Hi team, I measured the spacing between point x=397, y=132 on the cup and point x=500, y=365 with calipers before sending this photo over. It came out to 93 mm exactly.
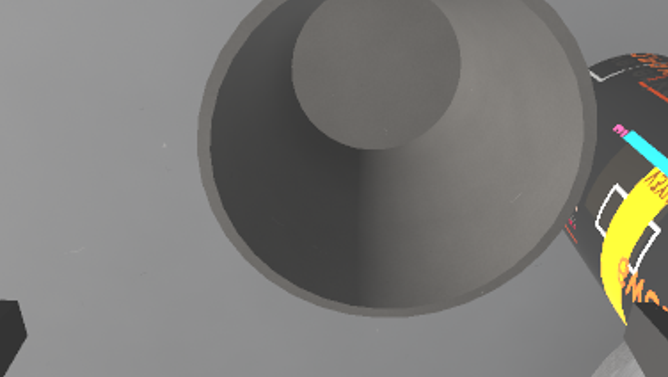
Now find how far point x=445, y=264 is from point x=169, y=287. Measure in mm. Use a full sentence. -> As the crow flies, point x=169, y=287 to point x=445, y=264 is 99 mm.
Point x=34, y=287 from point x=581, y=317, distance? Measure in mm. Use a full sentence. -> Measured in 3D, the distance from point x=34, y=287 to point x=581, y=317 is 174 mm.
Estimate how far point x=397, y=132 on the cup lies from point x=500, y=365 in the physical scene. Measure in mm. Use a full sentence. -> Taking depth into account, point x=397, y=132 on the cup and point x=500, y=365 are 93 mm apart.
